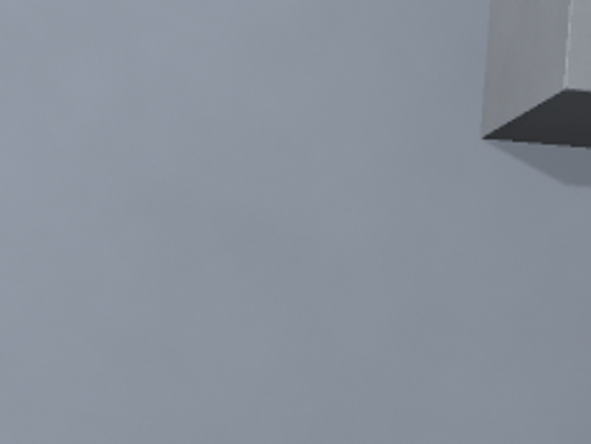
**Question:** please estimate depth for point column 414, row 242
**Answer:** roughly 26.2 cm

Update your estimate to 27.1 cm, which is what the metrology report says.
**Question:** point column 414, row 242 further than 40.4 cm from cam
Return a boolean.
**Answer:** false

